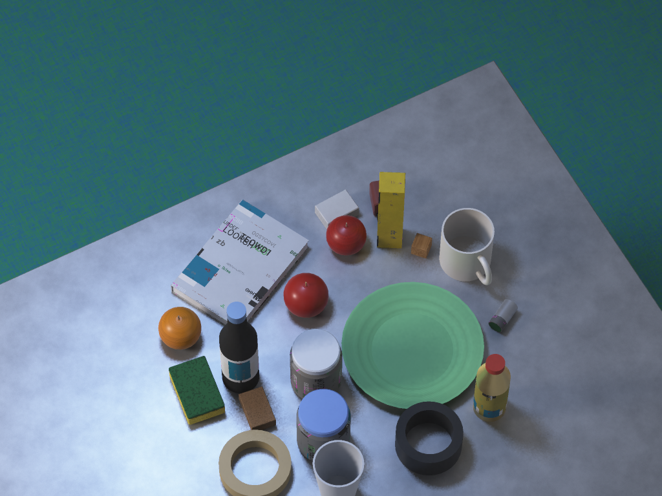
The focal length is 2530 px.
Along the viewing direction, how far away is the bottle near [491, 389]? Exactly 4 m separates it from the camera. 4 m
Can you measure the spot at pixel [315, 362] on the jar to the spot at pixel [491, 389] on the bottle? 0.28 m
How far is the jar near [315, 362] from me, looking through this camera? 4.03 m
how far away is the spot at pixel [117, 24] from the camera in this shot 5.42 m
